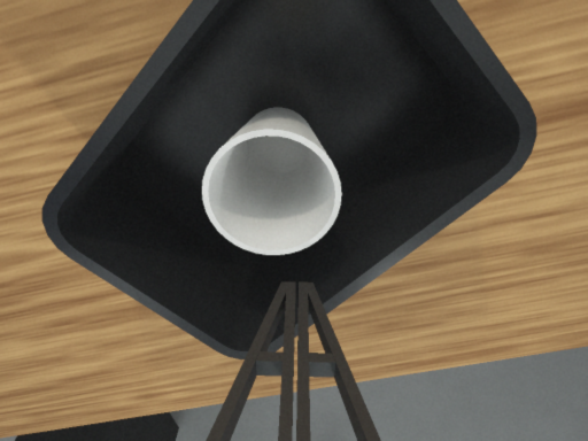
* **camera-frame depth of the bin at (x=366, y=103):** 255 millimetres
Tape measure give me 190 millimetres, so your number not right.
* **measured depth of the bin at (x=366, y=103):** 190 millimetres
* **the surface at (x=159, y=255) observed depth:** 190 millimetres
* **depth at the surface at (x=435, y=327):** 266 millimetres
